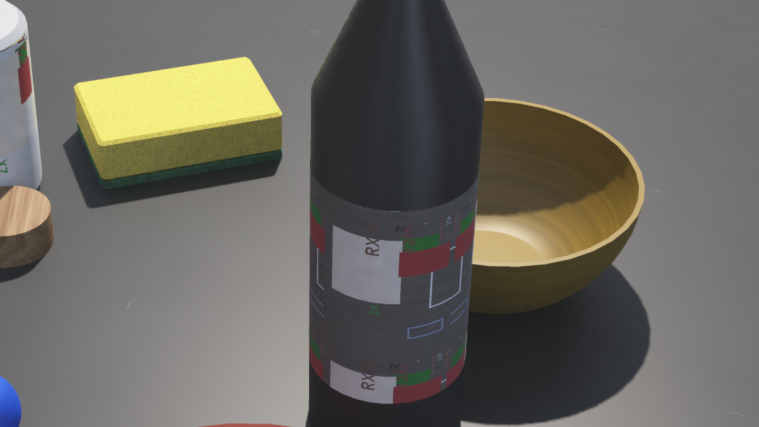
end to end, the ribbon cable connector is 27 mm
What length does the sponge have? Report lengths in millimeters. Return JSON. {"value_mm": 120}
